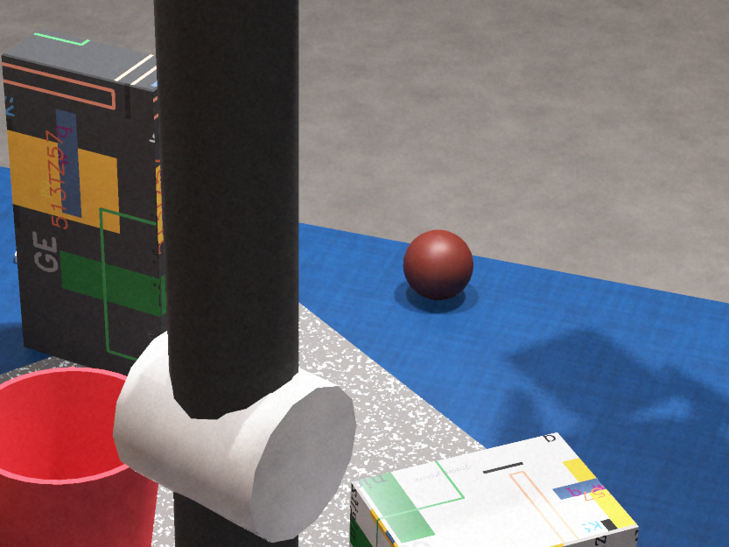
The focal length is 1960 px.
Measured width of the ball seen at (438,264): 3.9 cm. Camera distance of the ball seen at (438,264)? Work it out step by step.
Actual size ≈ 3.9 cm (from the question)
Edge pixels: (403, 264), (473, 264)
Size in pixels = 473 - 403 = 70 px
Depth = focal length * actual size / size in pixels = 1960 * 3.9 / 70 = 109.2 cm
